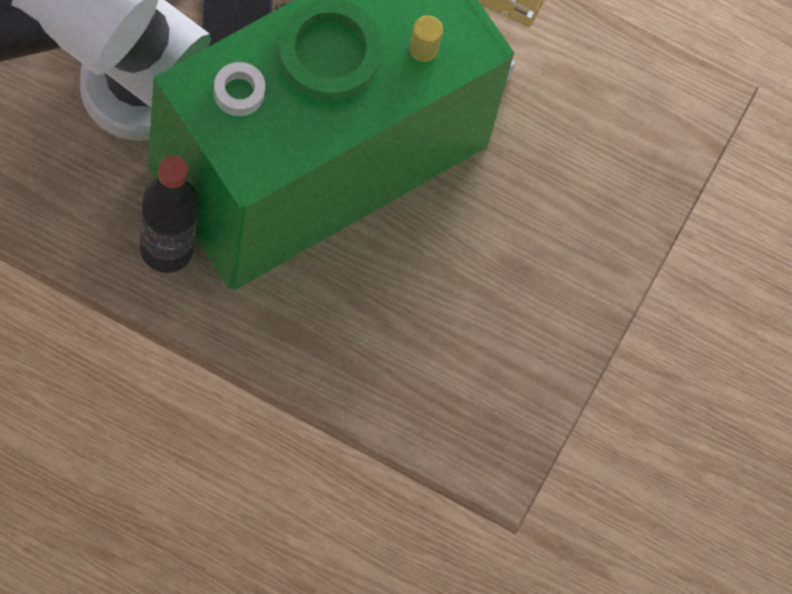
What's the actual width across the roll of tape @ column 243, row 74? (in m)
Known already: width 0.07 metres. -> 0.07 m.
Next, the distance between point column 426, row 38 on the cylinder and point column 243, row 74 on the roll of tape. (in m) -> 0.26 m.
